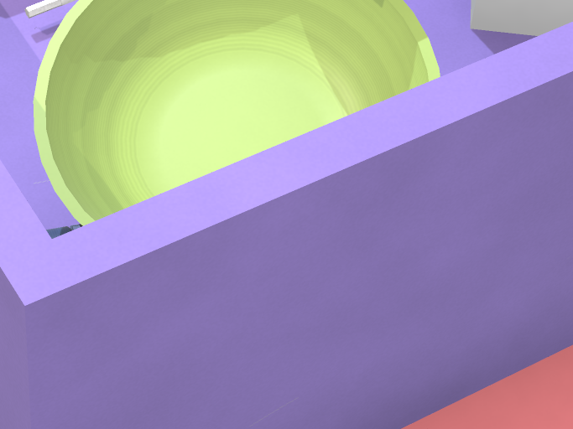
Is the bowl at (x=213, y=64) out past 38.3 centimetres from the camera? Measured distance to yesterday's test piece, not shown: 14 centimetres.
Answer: Yes
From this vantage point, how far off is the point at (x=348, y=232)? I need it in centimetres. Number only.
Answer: 42.4
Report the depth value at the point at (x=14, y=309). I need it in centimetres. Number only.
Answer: 38.7
